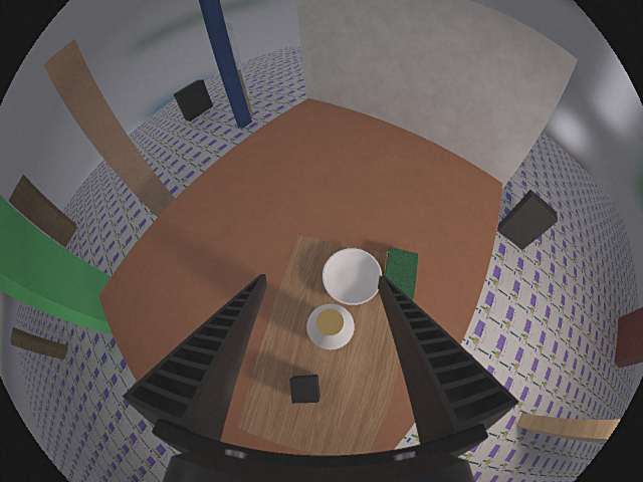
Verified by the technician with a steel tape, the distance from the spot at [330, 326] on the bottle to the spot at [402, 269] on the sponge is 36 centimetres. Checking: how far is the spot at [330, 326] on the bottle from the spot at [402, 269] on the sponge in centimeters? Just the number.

36

